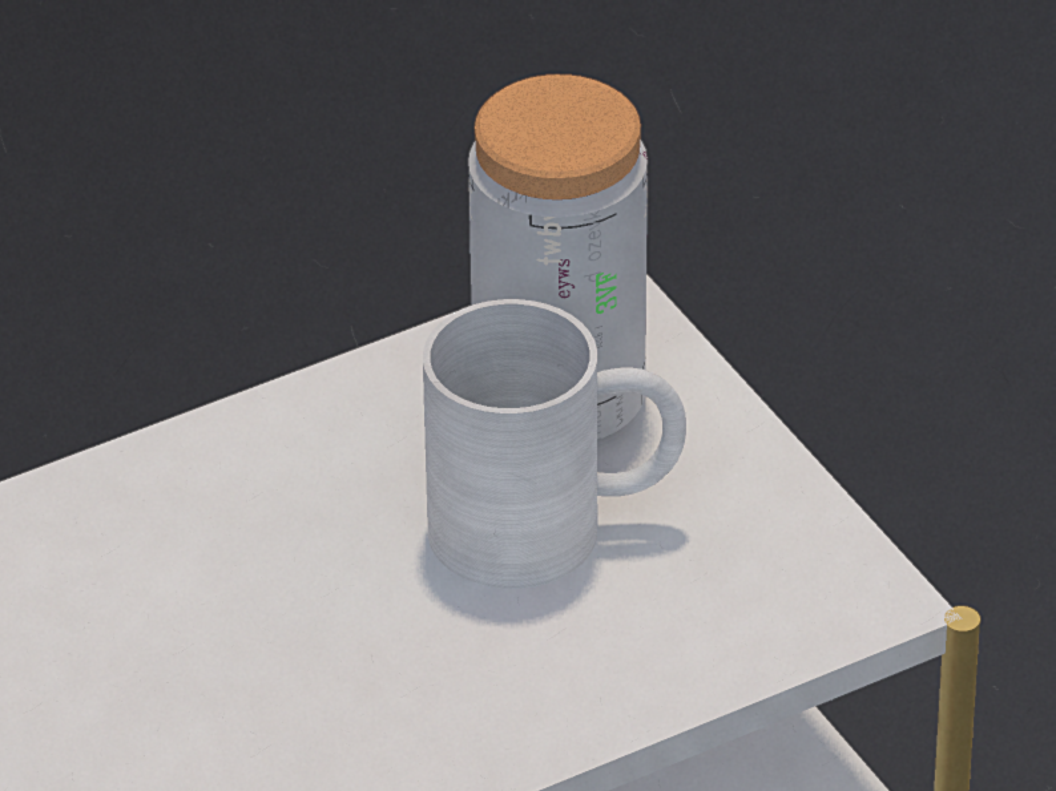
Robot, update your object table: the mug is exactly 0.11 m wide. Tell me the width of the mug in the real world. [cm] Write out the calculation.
Physical span ≈ 11.0 cm (from the question)
There's nothing to calculate: the width is 11.0 cm.
